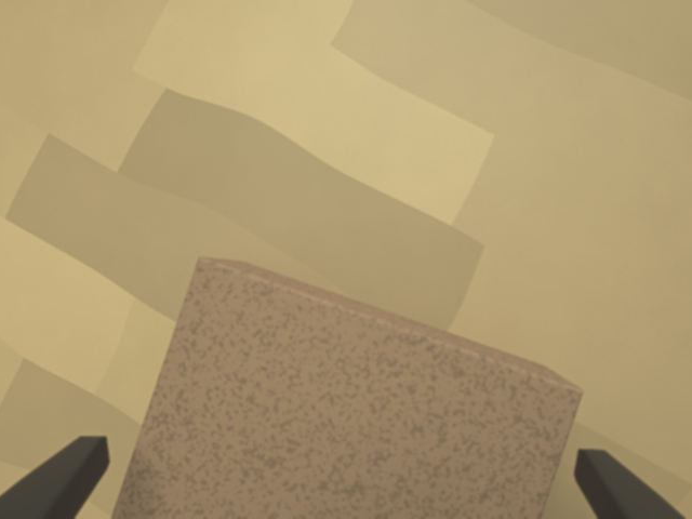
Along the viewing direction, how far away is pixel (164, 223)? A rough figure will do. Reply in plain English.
I'd say 17 cm.
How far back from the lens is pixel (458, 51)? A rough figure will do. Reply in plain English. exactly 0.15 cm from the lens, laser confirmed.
Roughly 16 cm. The 0.15 cm figure must have the wrong number or unit.
